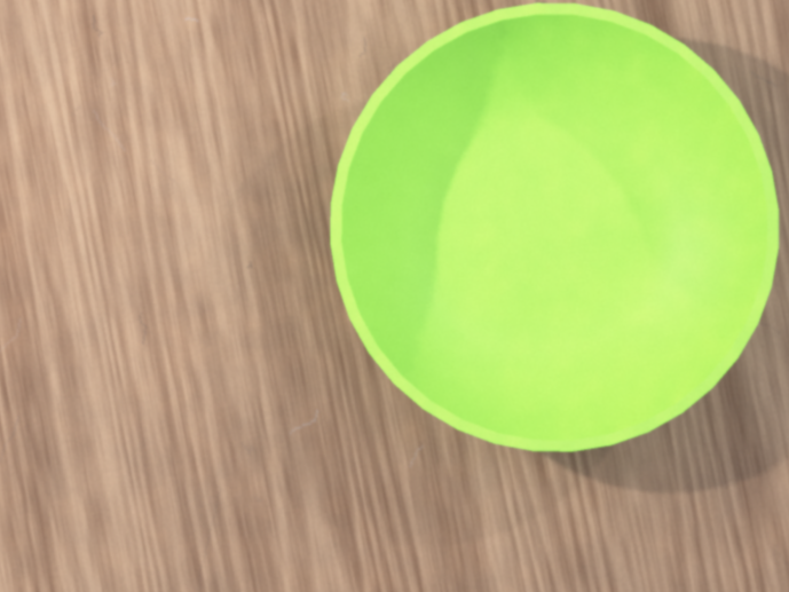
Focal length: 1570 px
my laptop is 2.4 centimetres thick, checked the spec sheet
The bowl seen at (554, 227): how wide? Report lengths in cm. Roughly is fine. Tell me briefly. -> The true width of the bowl seen at (554, 227) is 13 centimetres.
